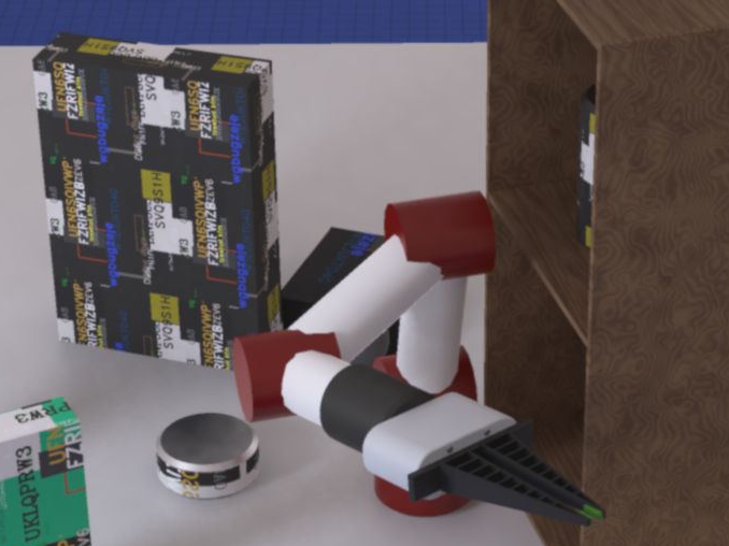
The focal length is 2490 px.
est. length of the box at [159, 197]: 0.3 m
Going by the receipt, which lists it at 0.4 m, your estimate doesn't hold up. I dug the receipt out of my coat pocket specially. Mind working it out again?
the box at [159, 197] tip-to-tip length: 0.4 m
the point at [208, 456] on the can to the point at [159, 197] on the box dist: 0.3 m
